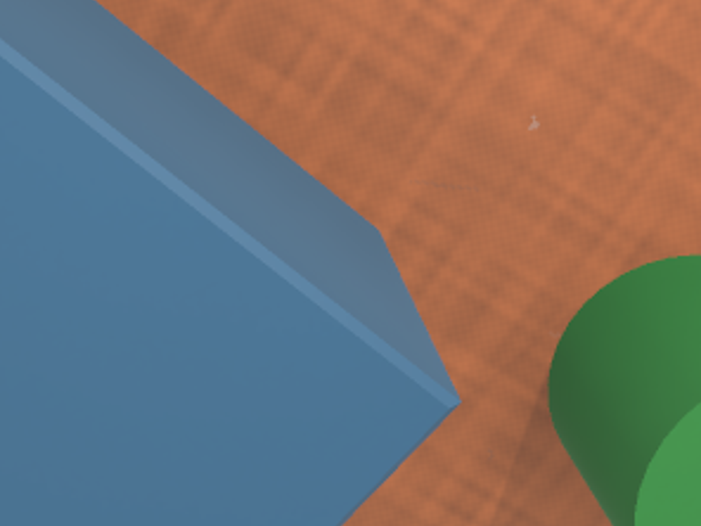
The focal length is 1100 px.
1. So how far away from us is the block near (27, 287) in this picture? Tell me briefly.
Roughly 8.7 centimeters from the viewpoint.
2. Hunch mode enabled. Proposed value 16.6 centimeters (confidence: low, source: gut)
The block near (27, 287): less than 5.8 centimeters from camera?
No
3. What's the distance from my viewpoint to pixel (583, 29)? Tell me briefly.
13.3 centimeters, roughly.
